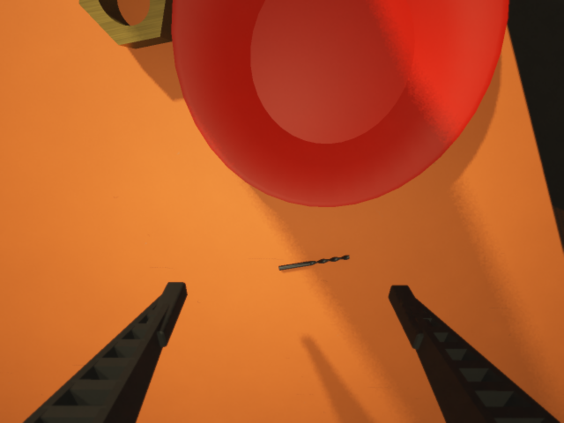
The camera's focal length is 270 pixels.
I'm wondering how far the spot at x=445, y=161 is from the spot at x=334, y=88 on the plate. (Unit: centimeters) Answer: Roughly 8.2 cm
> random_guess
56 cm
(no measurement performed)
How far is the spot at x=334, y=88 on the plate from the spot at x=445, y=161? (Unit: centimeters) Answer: Roughly 8.2 cm
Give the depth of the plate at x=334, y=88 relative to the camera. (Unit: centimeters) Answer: Roughly 13.9 cm
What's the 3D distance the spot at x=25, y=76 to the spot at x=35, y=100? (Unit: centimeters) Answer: Roughly 1.1 cm
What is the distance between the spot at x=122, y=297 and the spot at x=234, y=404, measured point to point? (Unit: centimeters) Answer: Roughly 15.8 cm
